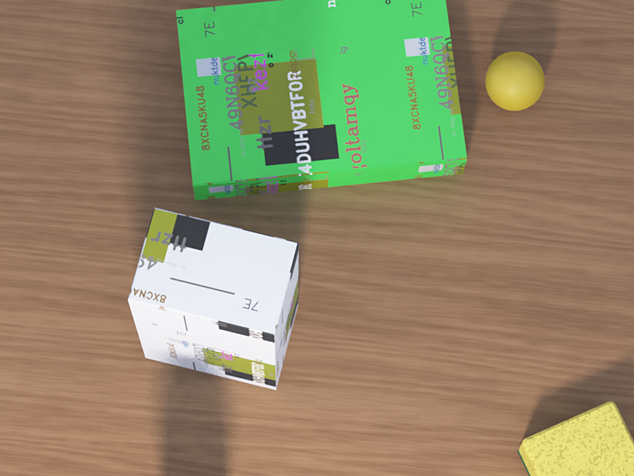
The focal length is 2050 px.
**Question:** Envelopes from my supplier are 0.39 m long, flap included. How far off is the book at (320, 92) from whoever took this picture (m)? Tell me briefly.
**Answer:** 1.47 m or so.

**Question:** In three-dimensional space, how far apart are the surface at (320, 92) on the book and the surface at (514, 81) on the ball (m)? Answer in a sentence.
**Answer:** They're about 0.14 m apart.

